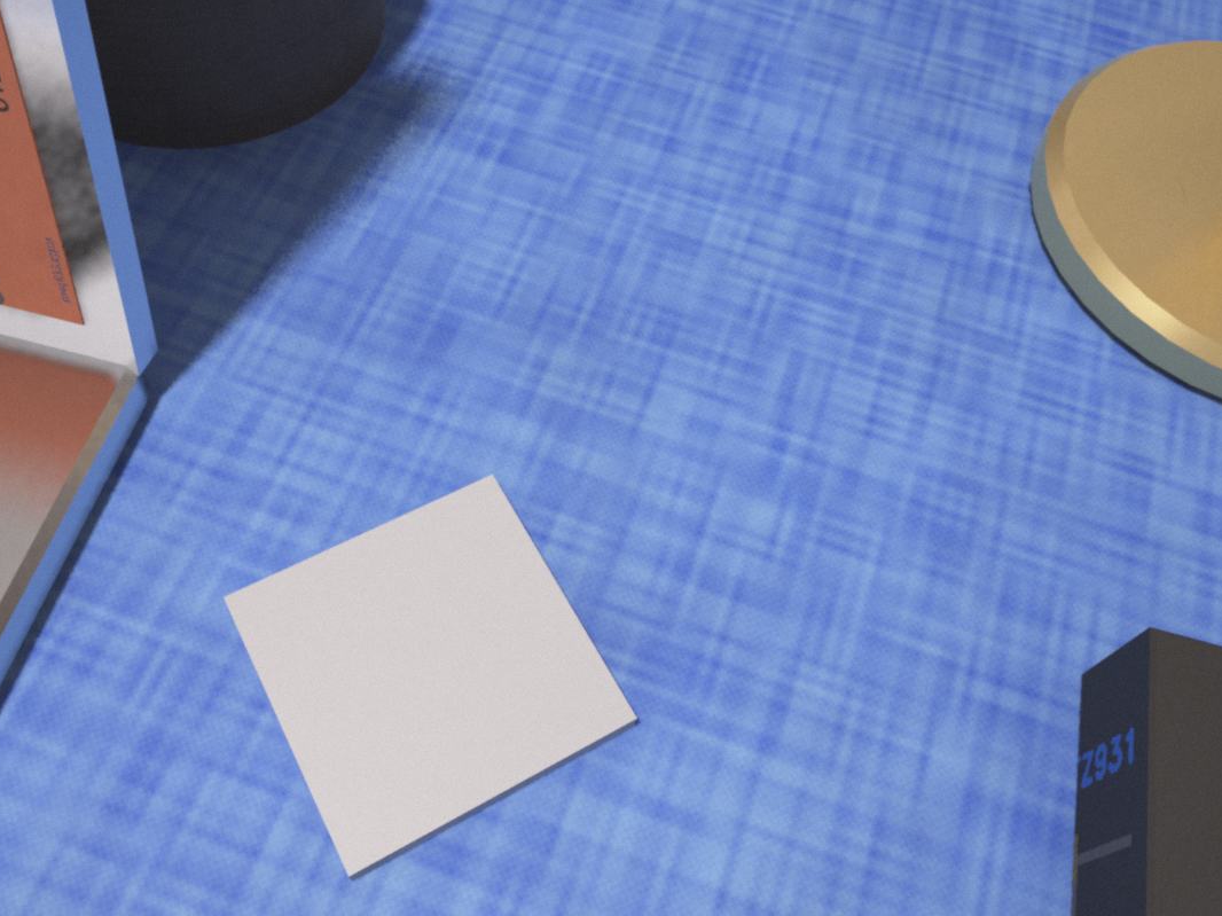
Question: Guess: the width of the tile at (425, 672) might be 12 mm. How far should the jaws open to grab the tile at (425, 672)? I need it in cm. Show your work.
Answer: Distance from the camera ≈ 20.3 cm
Opposite edges: (287, 739), (571, 608)
Apparent size = sqrt((571 - 287)^2 + (739 - 608)^2) = 313 px
Focal length ≈ 1140 px
True size = distance from the camera * apparent size / focal length = 20.3 * 313 / 1140 = 5.6 cm
